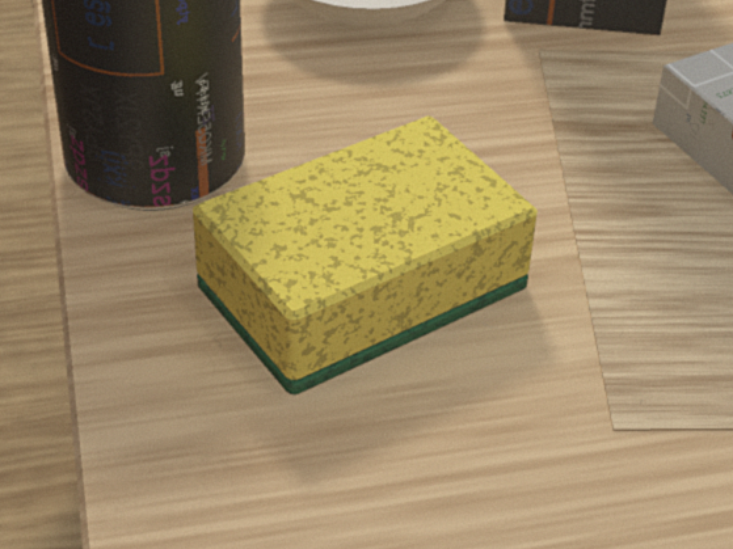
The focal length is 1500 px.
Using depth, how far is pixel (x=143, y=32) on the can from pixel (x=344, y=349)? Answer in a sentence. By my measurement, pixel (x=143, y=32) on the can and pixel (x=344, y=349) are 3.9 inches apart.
I get 3.9 inches.
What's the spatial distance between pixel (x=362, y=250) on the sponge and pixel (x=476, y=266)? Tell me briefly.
Straight line: 1.3 inches.
